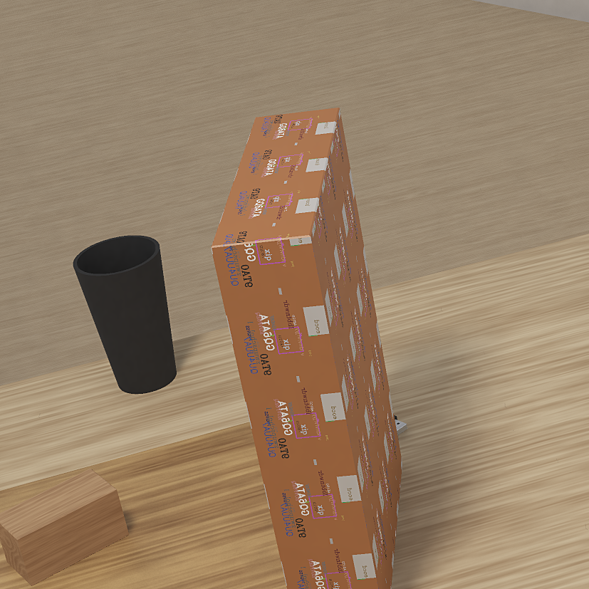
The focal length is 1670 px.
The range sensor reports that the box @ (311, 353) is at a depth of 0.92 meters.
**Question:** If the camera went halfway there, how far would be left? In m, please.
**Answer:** 0.46

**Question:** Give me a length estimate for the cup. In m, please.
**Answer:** 0.124

